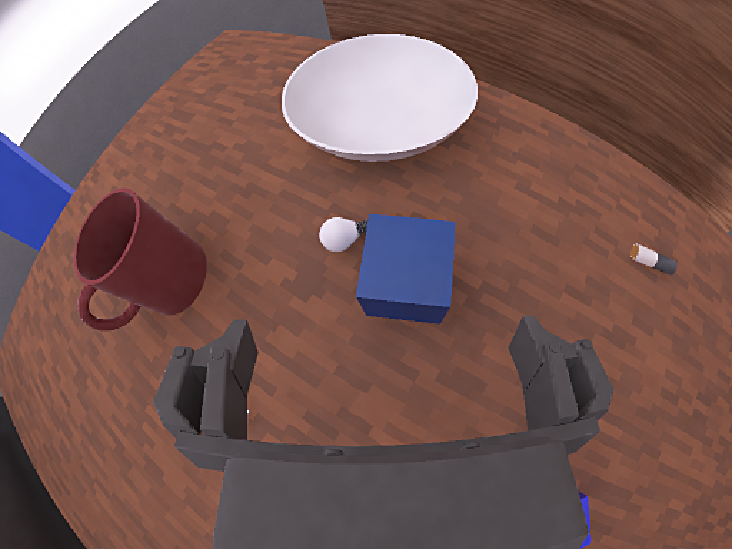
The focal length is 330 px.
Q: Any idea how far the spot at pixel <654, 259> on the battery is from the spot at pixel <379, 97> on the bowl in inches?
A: 11.8 inches
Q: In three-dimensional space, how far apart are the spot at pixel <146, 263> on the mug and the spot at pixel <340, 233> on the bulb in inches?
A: 5.5 inches
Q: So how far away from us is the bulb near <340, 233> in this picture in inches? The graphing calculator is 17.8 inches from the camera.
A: 9.1 inches
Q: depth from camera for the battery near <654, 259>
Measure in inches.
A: 8.1 inches
